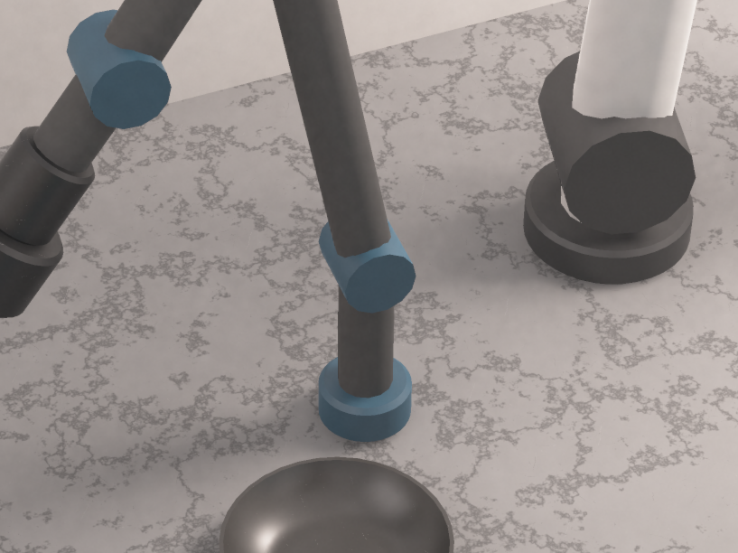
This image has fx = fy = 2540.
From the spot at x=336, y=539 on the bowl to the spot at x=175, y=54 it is 0.53m.
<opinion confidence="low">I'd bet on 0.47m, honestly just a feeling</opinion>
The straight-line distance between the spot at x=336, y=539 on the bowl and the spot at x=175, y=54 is 0.53m.
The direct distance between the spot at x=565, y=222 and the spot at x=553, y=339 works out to 0.1m.
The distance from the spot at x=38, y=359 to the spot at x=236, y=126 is 0.32m.
